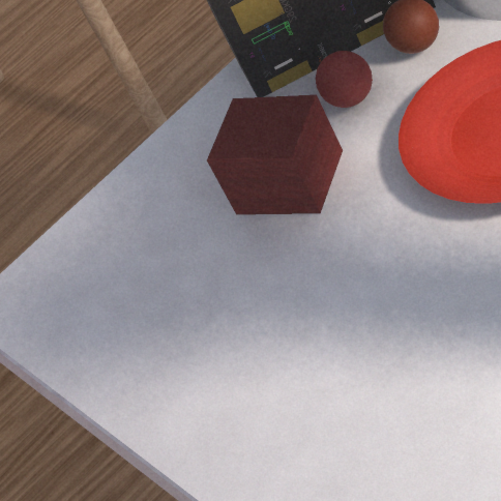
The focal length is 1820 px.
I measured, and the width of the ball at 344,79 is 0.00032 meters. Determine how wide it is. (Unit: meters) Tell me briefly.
About 0.04 meters, going by the photo. Is 0.00032 meters a typo?
